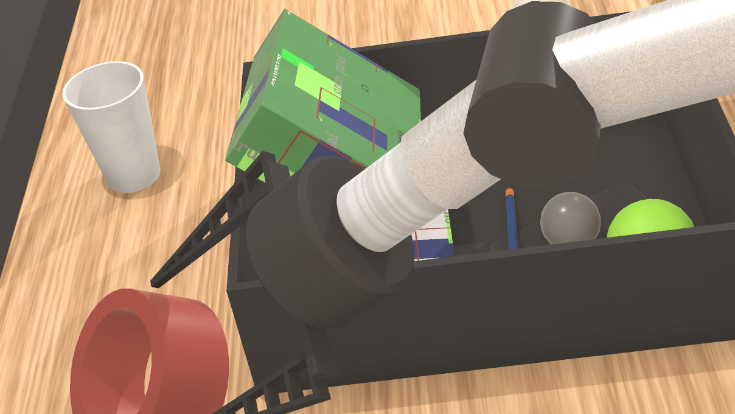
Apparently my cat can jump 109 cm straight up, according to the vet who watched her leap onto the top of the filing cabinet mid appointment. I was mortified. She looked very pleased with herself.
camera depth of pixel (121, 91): 114 cm
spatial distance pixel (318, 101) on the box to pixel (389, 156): 35 cm
